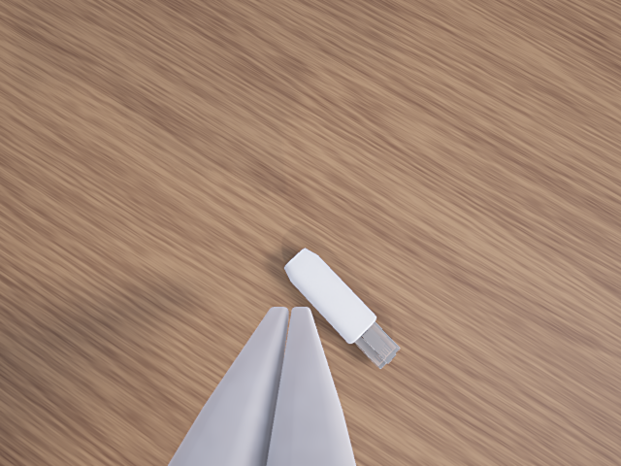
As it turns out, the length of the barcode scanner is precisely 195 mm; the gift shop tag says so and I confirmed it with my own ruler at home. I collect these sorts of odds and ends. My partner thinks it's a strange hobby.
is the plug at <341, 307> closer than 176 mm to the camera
yes
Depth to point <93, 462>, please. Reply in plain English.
Seen from the camera, point <93, 462> lies at a depth of 145 mm.
